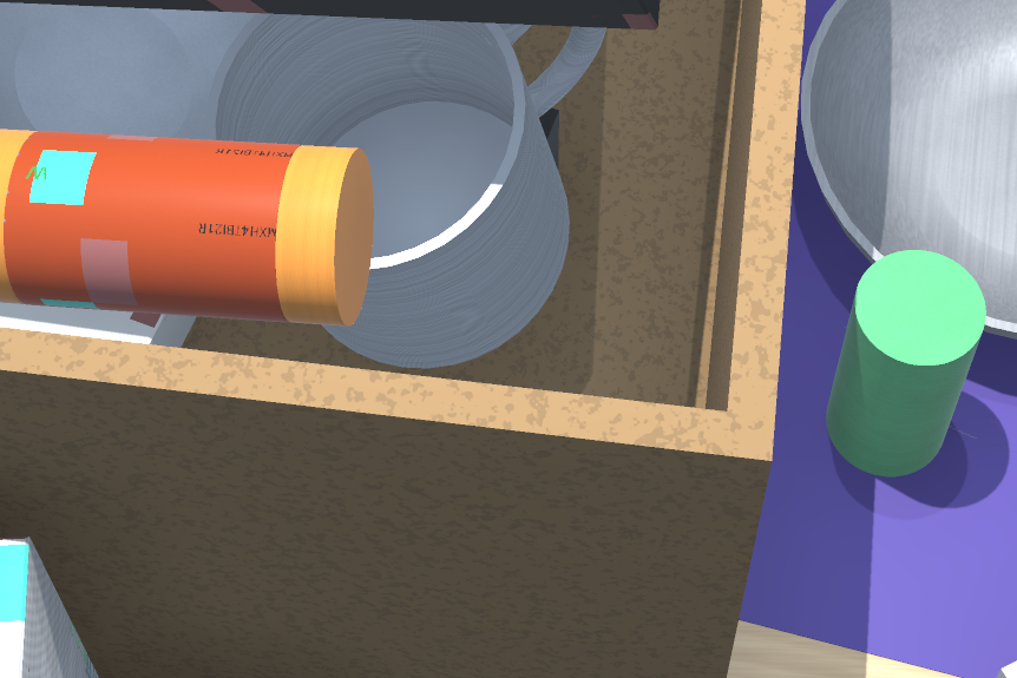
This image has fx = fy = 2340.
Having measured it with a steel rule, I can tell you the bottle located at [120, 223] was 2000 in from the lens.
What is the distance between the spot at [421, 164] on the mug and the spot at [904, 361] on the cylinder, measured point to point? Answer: 6.5 in.
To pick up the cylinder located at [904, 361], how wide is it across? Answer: 1.4 in.
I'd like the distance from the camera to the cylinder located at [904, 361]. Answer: 25.9 in.
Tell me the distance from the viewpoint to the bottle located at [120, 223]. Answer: Roughly 23.3 in. The 2000 in figure must have the wrong number or unit.
